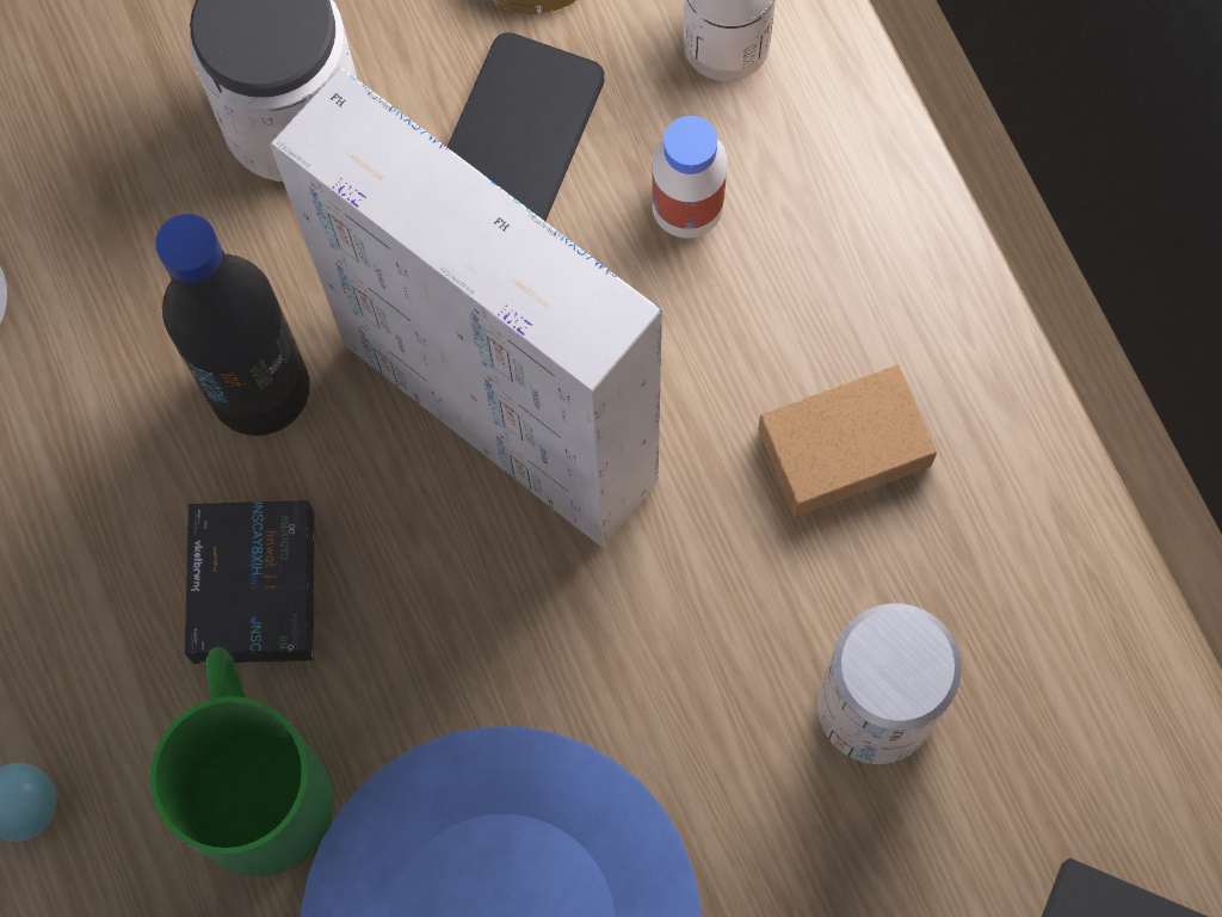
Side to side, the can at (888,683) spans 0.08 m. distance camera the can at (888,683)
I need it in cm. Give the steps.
True size ≈ 8.0 cm (given)
Endpoints: (829, 661), (946, 706)
Apparent size = √((946 − 829)² + (706 − 661)²) = 125 px
Focal length ≈ 2370 px
Depth = focal length × true size ÷ apparent size = 2370 × 8.0 ÷ 125 = 151.7 cm
